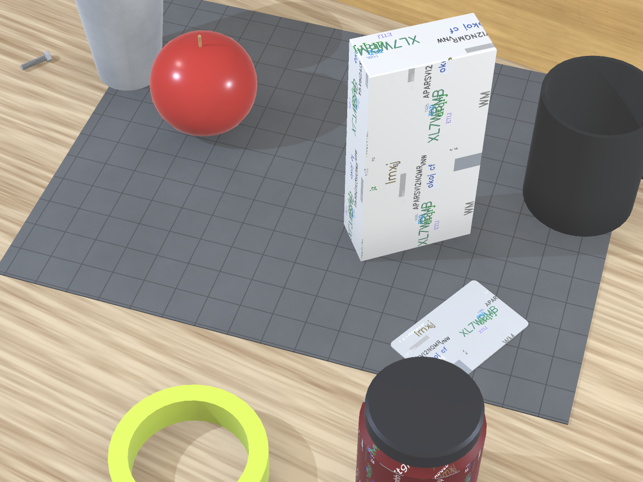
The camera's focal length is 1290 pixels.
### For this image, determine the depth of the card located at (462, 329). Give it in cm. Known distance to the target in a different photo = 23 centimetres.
Estimated at 90 centimetres.

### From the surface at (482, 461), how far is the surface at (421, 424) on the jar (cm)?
My estimate is 12.2 centimetres.

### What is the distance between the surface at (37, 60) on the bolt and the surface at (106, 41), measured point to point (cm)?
9.3 centimetres

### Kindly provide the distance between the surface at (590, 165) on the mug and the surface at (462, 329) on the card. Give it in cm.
14.5 centimetres or so.

